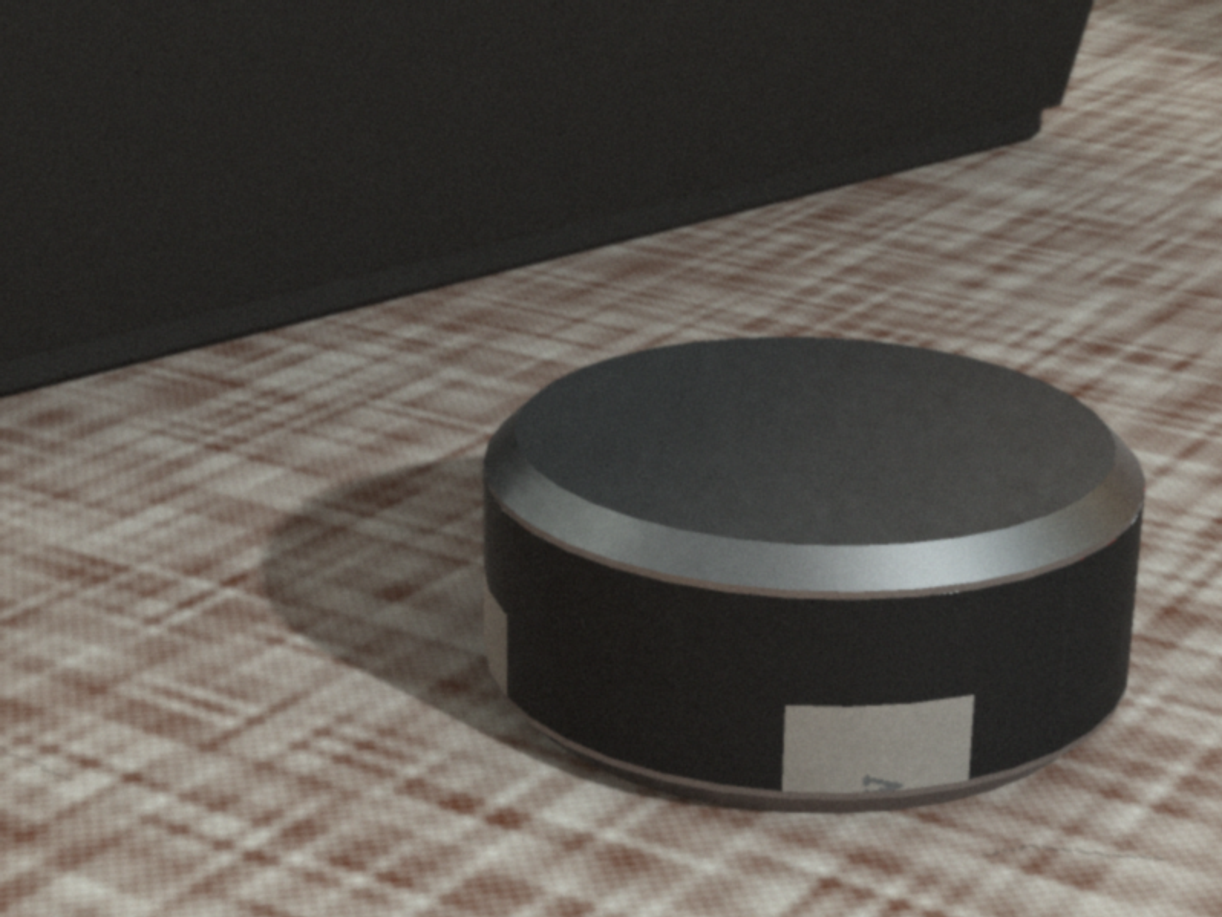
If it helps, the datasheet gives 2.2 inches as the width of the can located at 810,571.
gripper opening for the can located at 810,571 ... 2.2 inches
